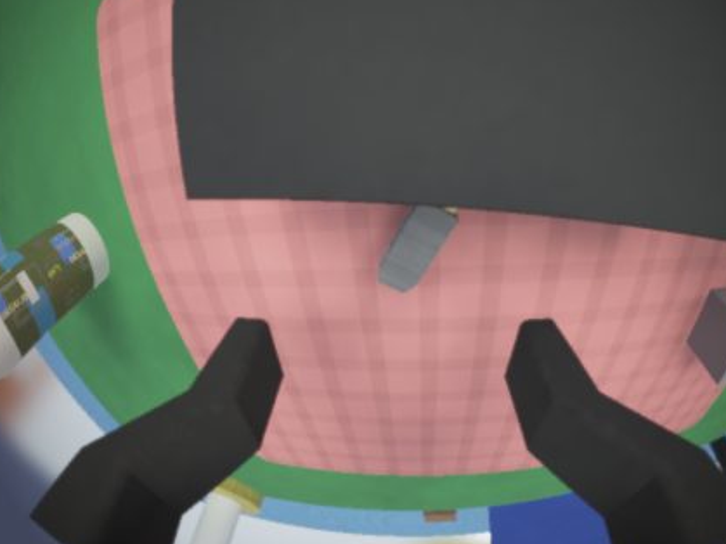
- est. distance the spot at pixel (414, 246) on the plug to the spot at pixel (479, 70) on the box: 0.08 metres
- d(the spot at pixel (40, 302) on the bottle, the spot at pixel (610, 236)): 0.28 metres
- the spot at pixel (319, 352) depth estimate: 0.17 metres
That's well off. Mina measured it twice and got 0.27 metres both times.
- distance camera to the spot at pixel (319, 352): 0.27 metres
